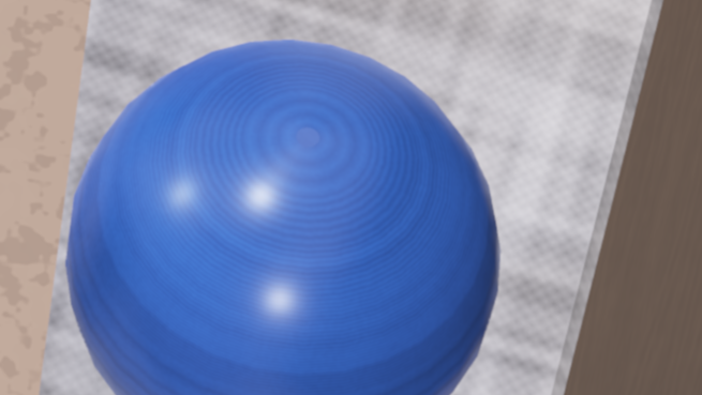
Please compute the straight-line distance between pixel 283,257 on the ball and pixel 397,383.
2.8 cm.
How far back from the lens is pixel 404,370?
73.8 cm.
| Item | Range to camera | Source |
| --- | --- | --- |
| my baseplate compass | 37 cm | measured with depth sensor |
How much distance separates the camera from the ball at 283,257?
72.7 cm.
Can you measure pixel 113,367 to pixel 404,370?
4.5 cm.
